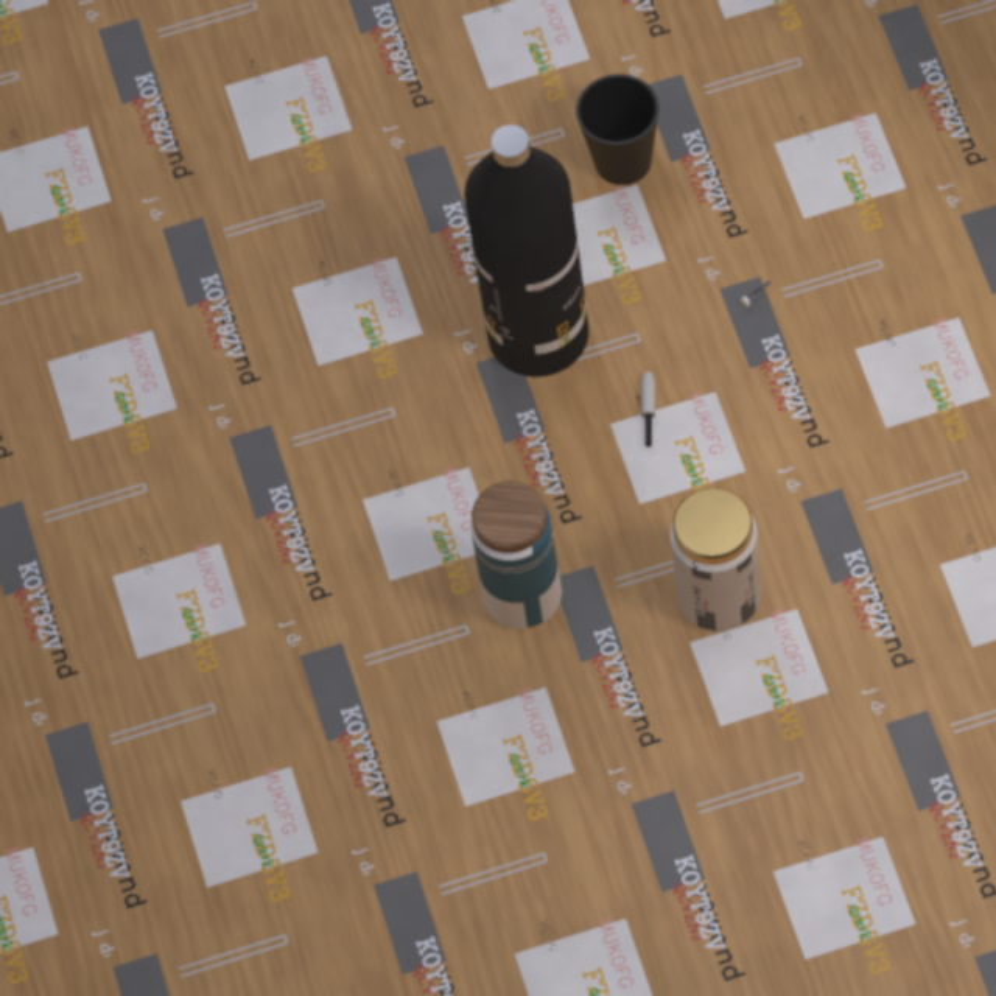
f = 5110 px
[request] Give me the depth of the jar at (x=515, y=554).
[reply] 4.16 m
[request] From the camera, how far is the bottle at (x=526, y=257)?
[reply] 4.21 m
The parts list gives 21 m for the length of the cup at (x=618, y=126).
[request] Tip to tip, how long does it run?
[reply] Roughly 0.1 m. The 21 m figure must have the wrong number or unit.
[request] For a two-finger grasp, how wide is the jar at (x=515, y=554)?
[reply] 0.06 m
